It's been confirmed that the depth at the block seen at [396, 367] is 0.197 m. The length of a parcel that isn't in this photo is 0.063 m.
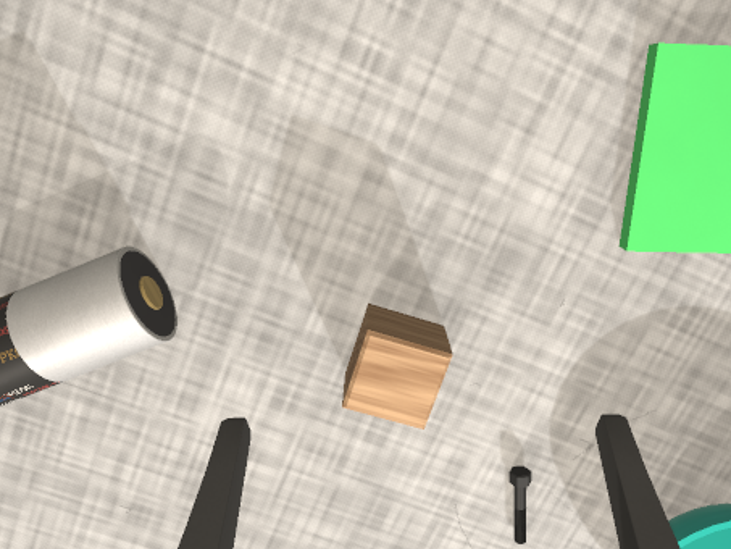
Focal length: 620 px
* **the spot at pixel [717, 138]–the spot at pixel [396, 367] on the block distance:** 0.128 m
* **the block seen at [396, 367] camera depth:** 0.197 m
